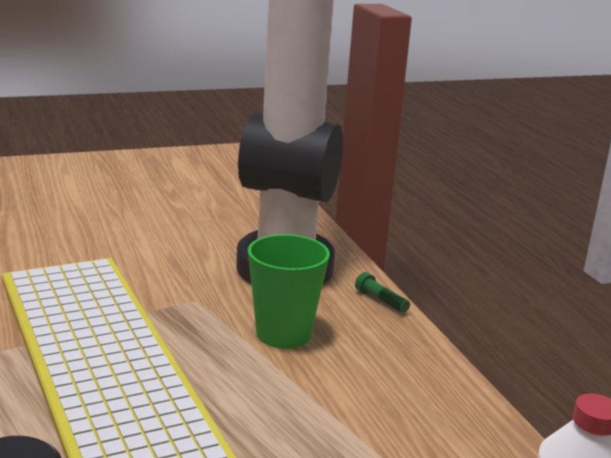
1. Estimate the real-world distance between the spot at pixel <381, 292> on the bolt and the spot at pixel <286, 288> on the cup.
173 millimeters.
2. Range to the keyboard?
811 millimeters.
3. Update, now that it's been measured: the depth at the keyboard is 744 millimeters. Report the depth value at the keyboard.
744 millimeters.
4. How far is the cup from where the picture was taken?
819 millimeters.
